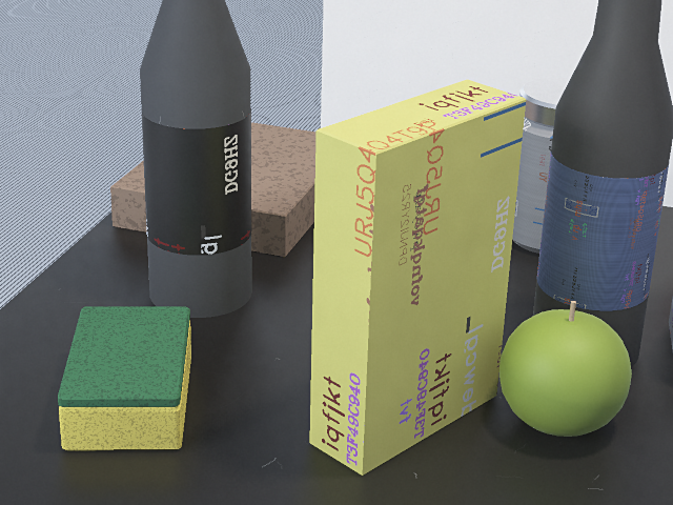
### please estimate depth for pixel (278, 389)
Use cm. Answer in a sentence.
The distance between the lens and pixel (278, 389) is 66.5 centimeters.

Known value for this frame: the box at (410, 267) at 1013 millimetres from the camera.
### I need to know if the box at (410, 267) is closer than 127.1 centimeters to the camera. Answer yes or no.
yes

